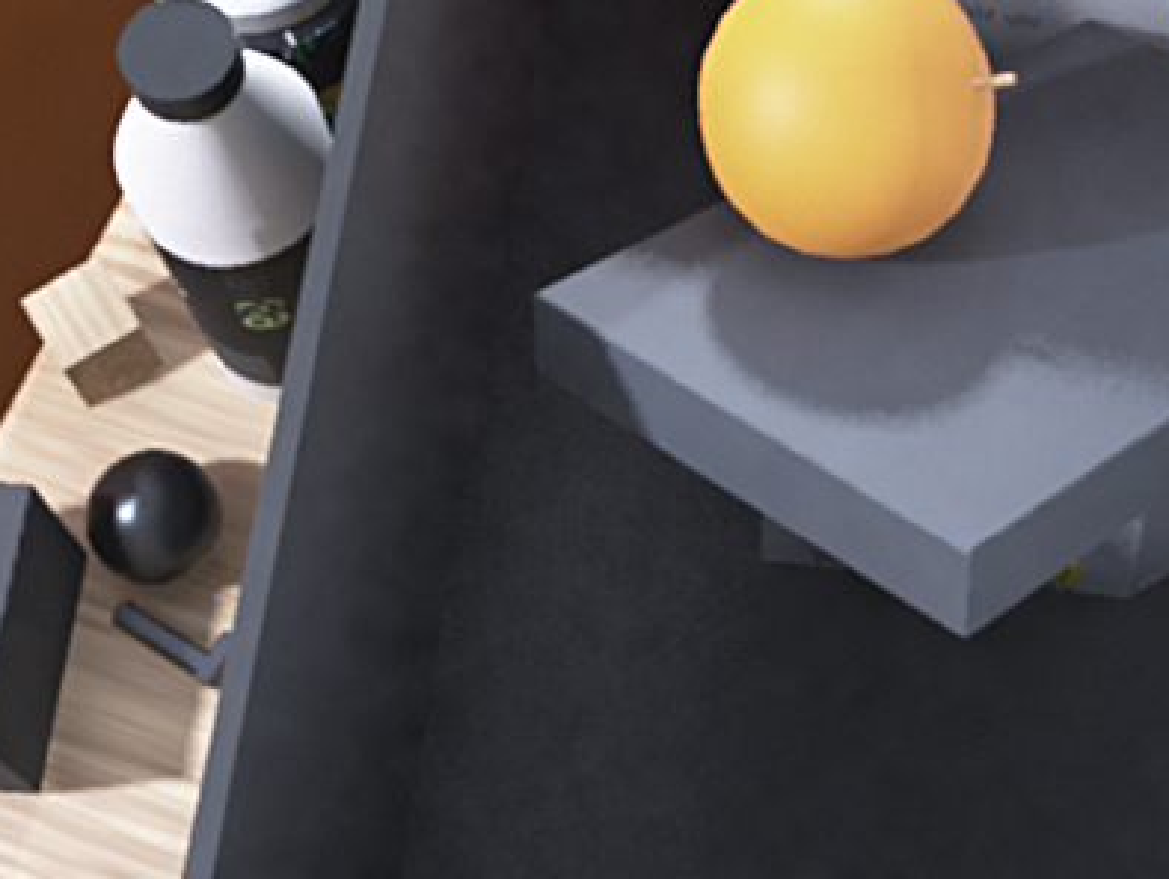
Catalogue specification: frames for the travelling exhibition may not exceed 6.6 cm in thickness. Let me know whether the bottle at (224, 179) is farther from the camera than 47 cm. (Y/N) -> Y
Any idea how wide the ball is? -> 3.8 cm
